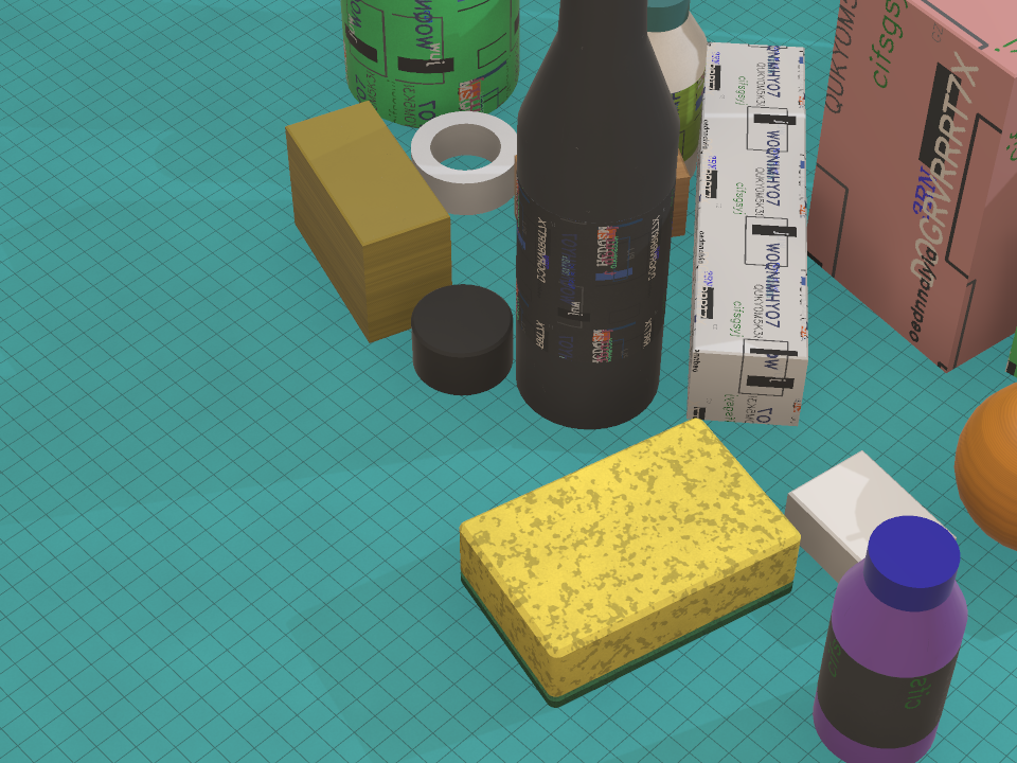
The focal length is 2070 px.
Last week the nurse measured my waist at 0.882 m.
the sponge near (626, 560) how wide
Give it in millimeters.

76 mm.

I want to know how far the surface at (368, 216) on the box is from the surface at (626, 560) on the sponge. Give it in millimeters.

188 mm.

